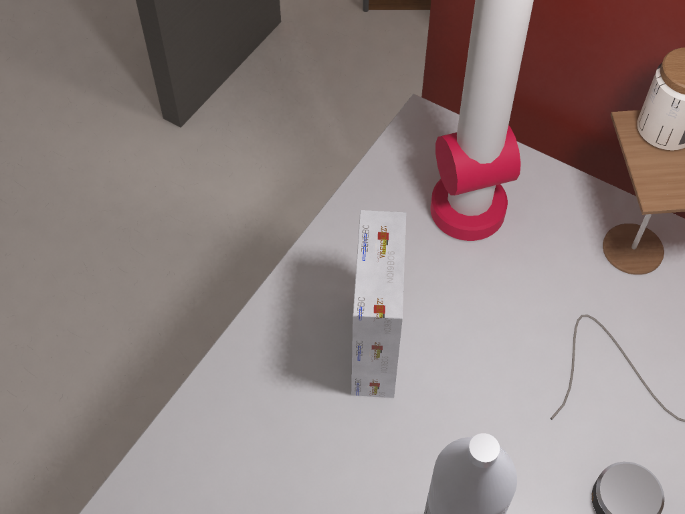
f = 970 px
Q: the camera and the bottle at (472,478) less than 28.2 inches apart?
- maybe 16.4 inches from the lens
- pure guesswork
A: no
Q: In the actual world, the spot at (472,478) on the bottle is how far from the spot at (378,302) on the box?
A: about 10.2 inches
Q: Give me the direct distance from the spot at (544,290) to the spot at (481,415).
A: about 8.9 inches
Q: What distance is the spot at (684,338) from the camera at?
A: about 54 inches
